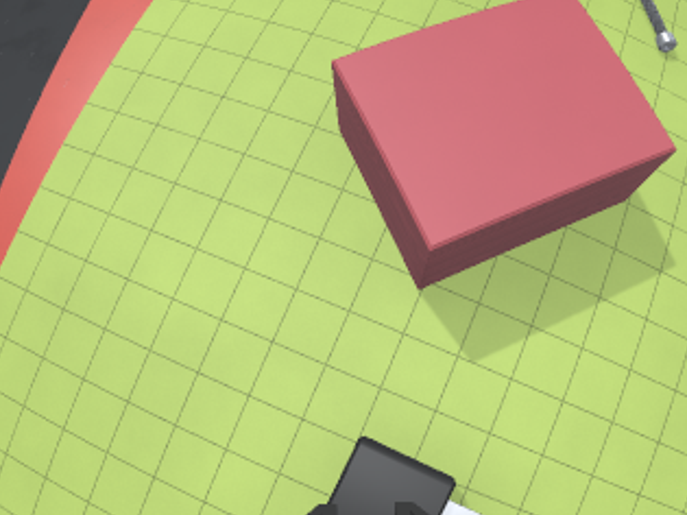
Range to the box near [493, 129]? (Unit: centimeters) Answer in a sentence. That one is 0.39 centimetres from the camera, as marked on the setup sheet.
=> 0.39 centimetres can't be right. It looks like about 15.1 centimetres.
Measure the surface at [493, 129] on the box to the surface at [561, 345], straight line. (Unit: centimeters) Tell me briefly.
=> Straight line: 7 centimetres.
